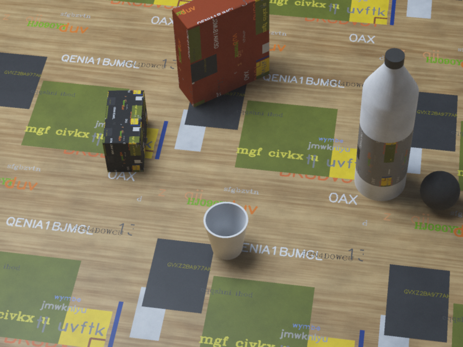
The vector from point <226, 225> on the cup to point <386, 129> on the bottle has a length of 0.31 m.
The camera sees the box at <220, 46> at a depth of 2.03 m.
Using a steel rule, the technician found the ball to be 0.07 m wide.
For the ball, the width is 0.07 m.
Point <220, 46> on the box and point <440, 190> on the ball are 0.49 m apart.
